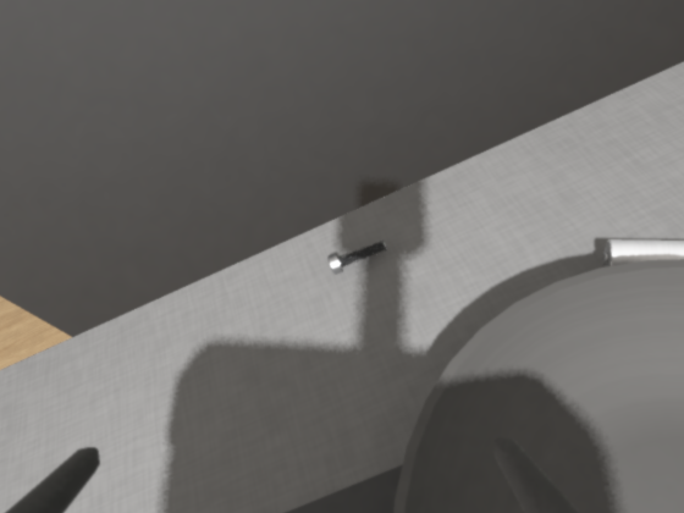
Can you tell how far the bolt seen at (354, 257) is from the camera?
211 mm
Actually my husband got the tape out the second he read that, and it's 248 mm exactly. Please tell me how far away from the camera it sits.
248 mm
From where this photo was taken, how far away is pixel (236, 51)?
585 mm
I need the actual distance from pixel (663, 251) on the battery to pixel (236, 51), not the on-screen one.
531 mm
